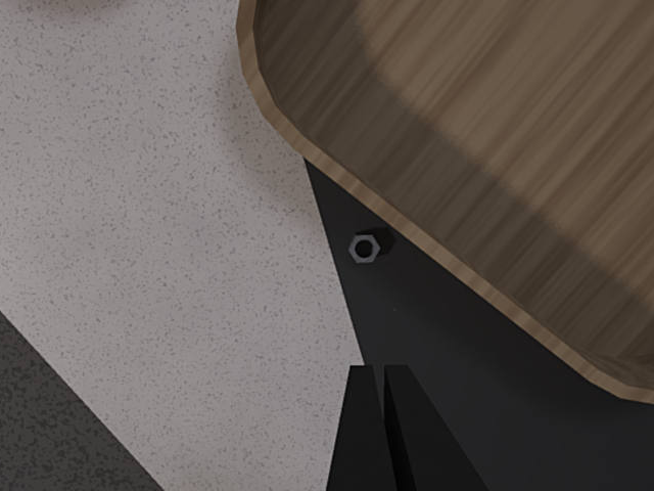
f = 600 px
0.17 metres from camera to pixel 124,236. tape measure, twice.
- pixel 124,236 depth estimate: 0.17 metres
